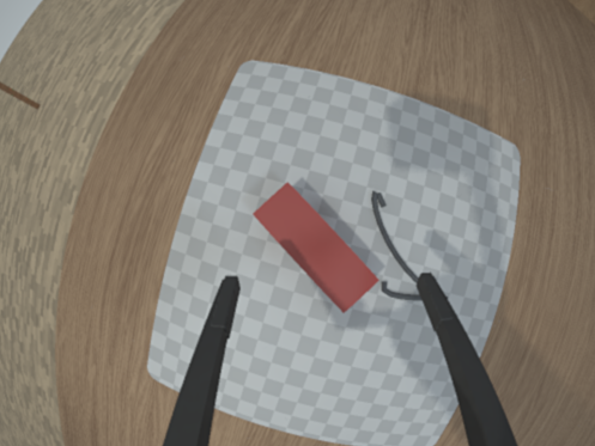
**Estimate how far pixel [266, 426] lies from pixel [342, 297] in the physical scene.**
Estimated: 0.15m.

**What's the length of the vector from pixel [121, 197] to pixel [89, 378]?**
Around 0.23m, point to point.

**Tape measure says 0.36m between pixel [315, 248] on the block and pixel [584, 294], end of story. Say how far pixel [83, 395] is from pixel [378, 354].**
I get 0.36m.

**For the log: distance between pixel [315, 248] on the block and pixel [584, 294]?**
I get 0.36m.

